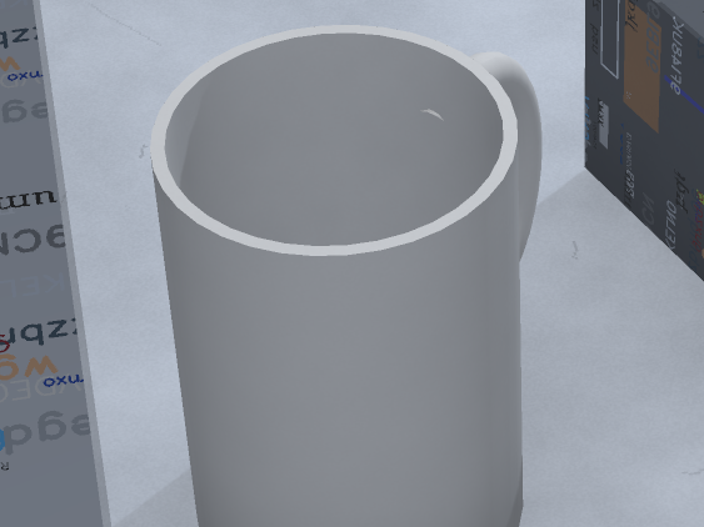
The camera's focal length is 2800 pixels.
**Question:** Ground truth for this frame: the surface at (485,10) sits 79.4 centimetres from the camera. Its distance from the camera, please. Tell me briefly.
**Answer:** 79.4 centimetres.

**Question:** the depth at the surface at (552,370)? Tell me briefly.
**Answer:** 68.2 centimetres.

